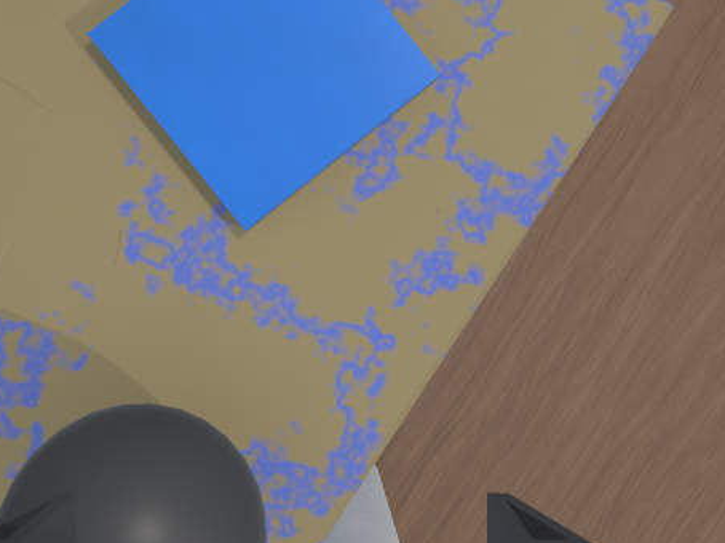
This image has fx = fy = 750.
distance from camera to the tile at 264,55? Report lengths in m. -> 0.216
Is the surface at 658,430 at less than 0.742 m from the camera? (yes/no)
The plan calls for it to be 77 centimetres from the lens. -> No
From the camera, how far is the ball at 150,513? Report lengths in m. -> 0.164
